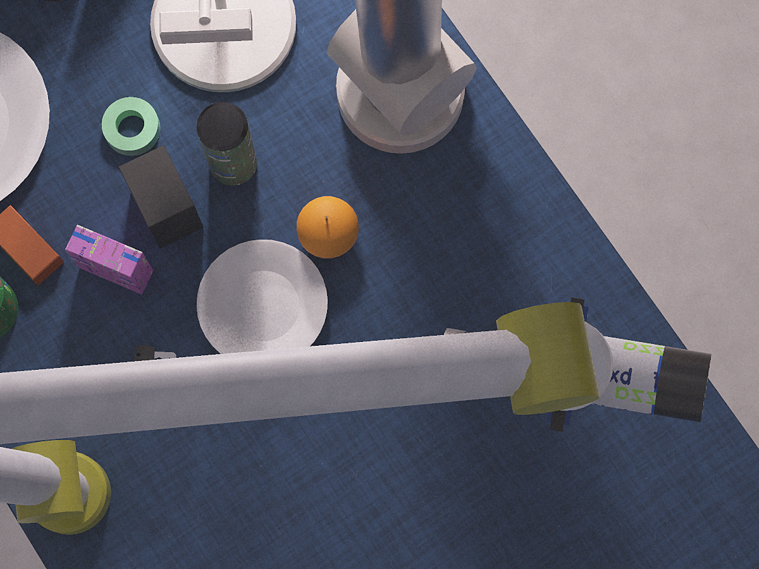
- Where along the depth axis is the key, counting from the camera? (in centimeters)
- 171 cm.
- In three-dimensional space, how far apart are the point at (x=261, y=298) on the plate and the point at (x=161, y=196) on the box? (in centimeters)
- 16 cm.
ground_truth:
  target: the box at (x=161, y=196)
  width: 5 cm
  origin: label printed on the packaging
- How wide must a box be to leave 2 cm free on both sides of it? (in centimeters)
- 9 cm.
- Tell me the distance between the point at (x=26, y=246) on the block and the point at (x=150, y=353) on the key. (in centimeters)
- 17 cm.
